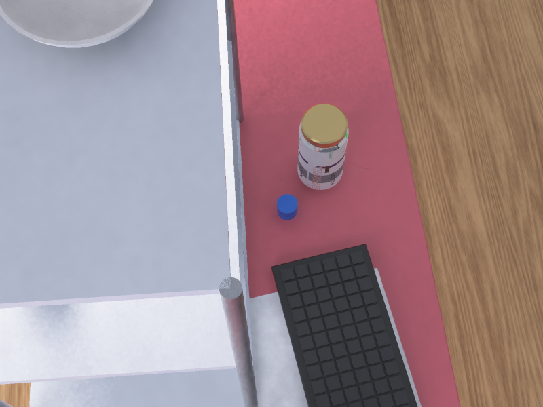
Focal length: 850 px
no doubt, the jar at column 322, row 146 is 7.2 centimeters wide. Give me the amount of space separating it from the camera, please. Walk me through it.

True span ≈ 7.2 cm (as stated)
Edge pixels: (299, 145), (345, 147)
Span in the image = √((345 - 299)² + (147 - 145)²) = 46 px
Depth = focal length · true span / span in the image = 850 · 7.2 / 46 = 133.0 cm
